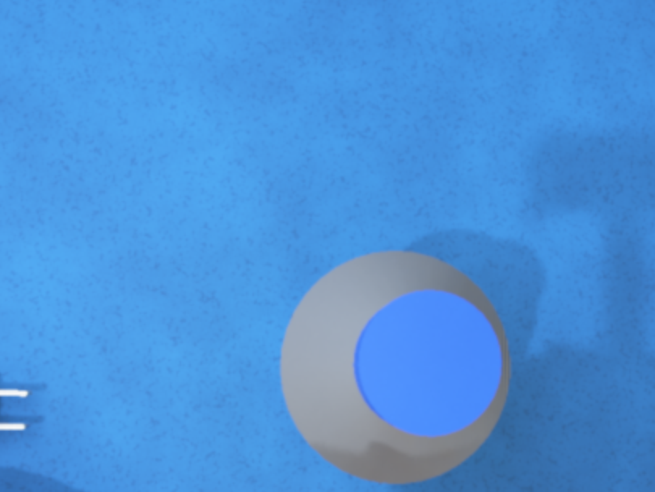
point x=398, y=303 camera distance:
156 millimetres
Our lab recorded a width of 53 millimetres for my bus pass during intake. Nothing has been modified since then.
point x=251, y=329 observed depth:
320 millimetres
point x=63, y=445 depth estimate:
310 millimetres
